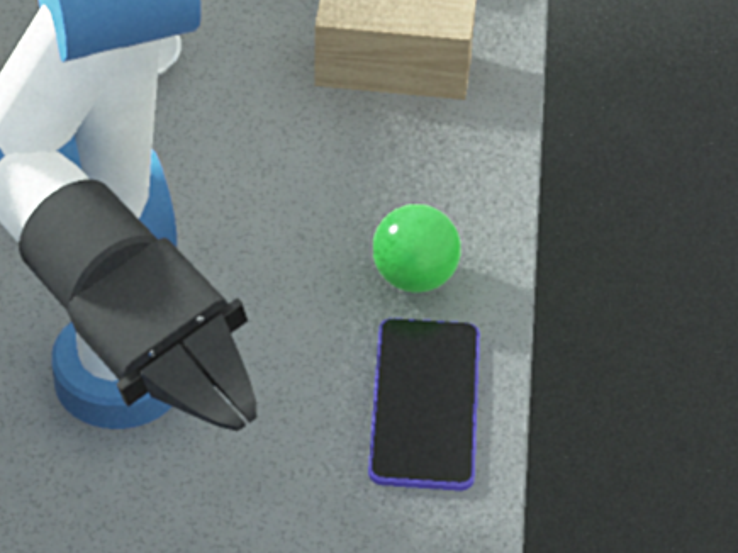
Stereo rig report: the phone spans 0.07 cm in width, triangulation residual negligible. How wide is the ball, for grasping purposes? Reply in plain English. Probably around 0.06 meters.
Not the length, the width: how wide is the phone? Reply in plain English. Roughly 0.07 meters. The 0.07 cm figure must have the wrong number or unit.
